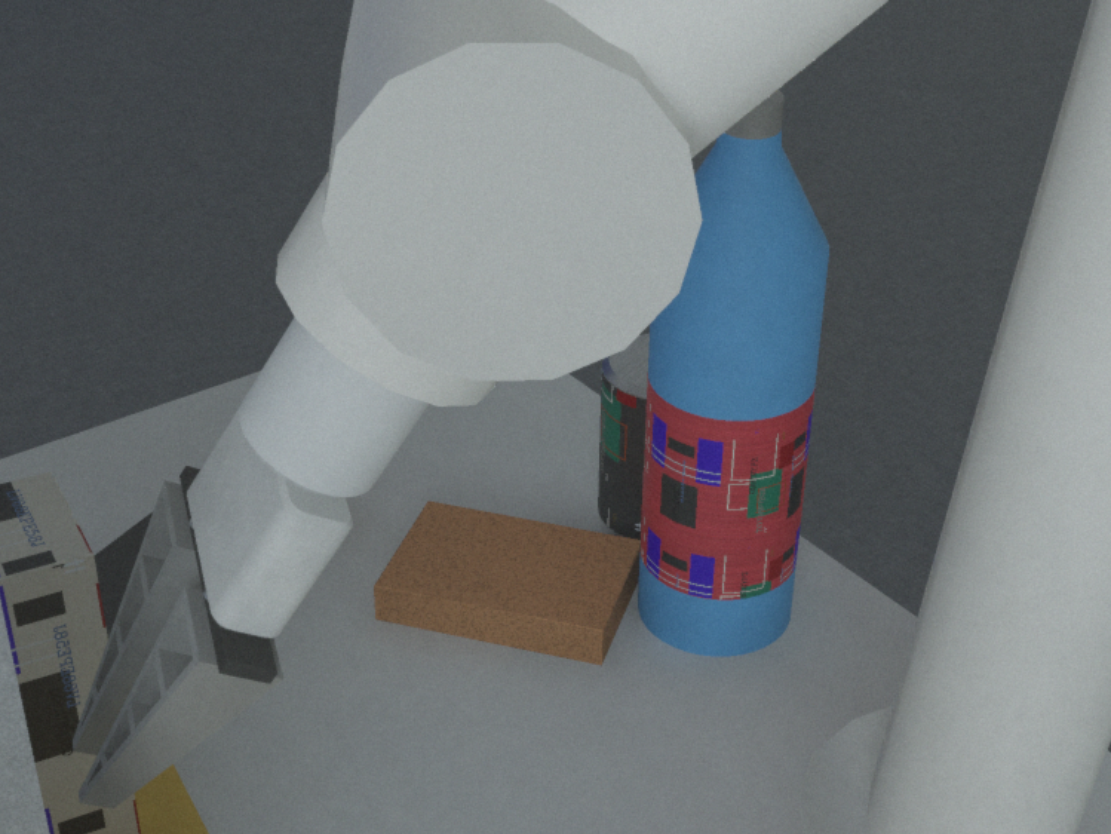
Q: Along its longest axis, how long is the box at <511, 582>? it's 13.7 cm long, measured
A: 13.7 cm.
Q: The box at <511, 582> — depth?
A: 100.6 cm.
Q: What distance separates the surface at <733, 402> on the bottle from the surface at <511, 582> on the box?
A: 18.4 cm.
